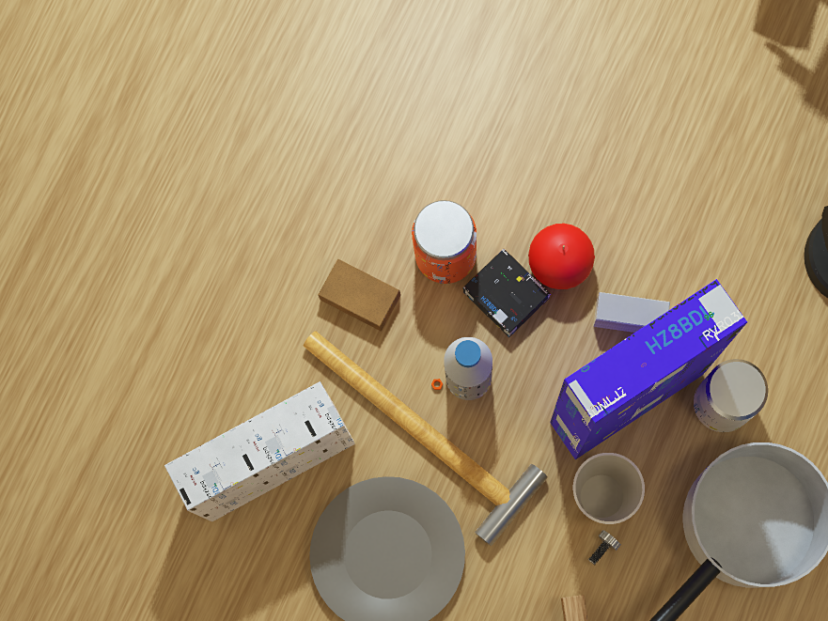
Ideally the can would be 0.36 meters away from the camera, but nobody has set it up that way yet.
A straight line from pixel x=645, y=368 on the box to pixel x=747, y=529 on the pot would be 0.37 meters long.
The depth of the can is 1.73 meters.
